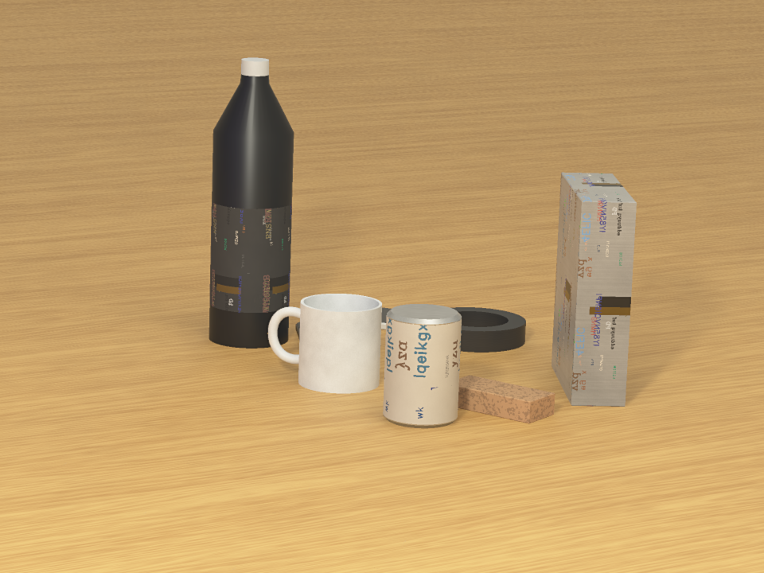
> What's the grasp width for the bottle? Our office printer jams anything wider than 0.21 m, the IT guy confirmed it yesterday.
0.09 m.
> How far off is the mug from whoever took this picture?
2.67 m.
